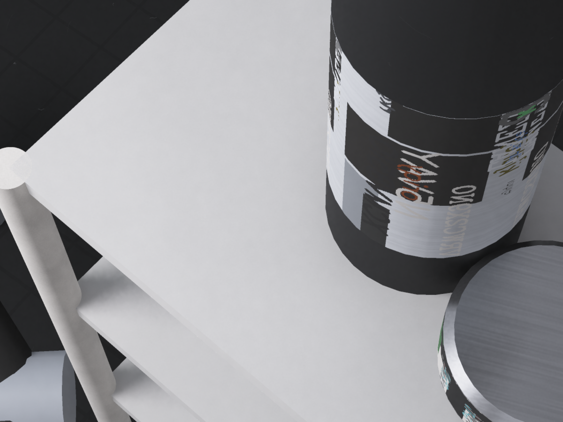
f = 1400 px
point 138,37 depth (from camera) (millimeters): 1402
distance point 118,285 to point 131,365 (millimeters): 155
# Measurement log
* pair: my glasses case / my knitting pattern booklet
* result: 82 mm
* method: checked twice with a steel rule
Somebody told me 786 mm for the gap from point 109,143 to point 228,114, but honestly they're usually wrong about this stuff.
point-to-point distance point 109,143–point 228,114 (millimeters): 56
